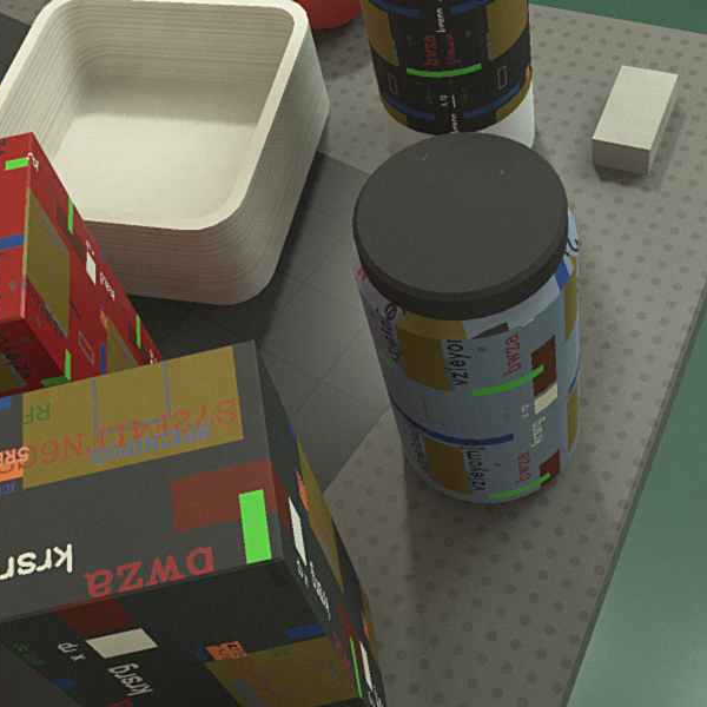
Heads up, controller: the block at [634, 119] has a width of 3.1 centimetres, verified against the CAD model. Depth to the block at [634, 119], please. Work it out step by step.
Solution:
Physical size ≈ 3.1 cm, as given
Edges: (605, 108), (663, 129)
Size in the image = sqrt((663 - 605)^2 + (129 - 108)^2) = 62 px
Focal length ≈ 1160 px
Distance = focal length * physical size / size in the image = 1160 * 3.1 / 62 = 58.0 cm
